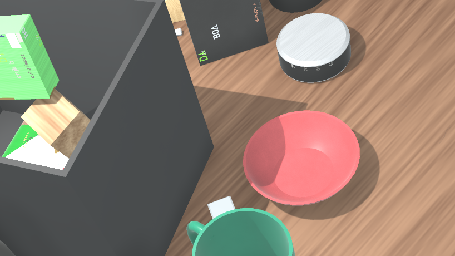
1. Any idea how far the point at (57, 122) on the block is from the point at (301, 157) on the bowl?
around 265 mm
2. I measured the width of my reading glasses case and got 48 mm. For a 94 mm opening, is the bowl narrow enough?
no
